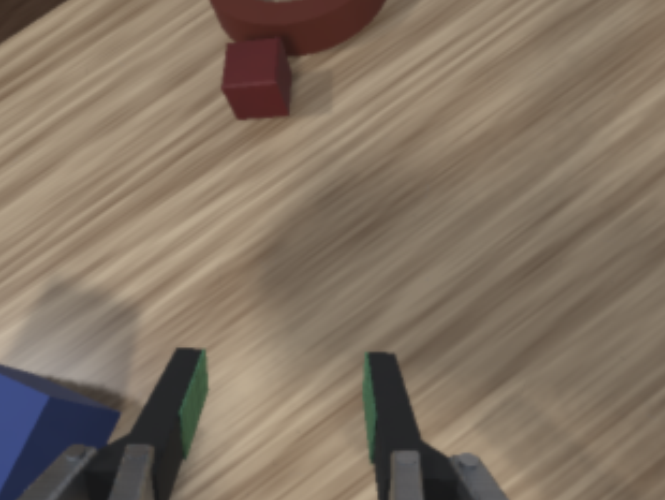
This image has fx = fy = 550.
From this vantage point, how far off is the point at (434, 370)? I'd estimate 23.2 cm.
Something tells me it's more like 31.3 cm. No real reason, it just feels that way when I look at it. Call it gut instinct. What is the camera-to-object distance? Roughly 23.2 cm from the viewpoint.
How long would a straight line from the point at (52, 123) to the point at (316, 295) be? Roughly 19.4 cm.
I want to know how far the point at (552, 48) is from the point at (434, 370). It comes to 17.4 cm.
